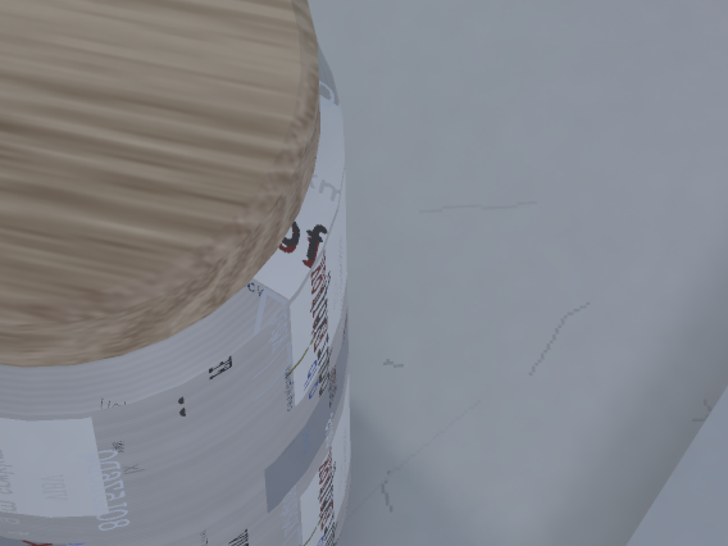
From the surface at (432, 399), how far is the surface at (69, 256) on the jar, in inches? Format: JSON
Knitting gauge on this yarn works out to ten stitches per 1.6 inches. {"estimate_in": 5.3}
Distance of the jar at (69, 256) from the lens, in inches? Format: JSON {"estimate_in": 14.4}
